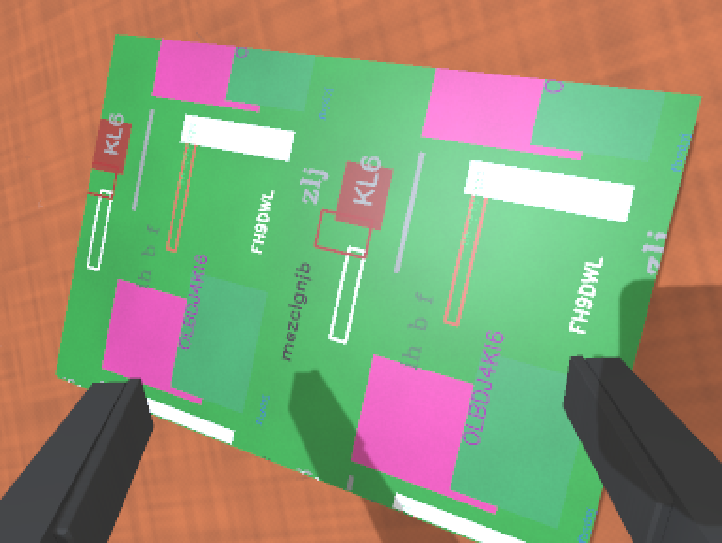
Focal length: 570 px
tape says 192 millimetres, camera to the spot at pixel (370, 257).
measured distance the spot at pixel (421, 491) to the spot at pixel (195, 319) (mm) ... 102
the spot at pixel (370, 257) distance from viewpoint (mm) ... 192
